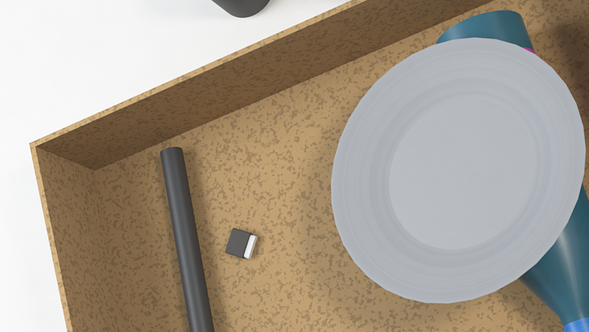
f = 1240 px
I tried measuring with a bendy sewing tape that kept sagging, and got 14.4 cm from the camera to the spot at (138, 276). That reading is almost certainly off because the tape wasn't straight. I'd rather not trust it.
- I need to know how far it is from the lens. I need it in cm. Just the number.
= 134.5
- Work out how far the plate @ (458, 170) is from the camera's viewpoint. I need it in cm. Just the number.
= 113.1
